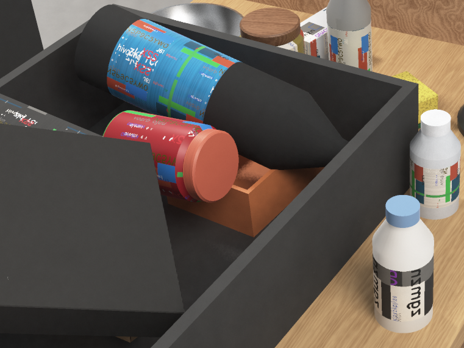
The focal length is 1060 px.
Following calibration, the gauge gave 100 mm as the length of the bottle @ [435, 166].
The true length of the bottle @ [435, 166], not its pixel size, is 100 mm.
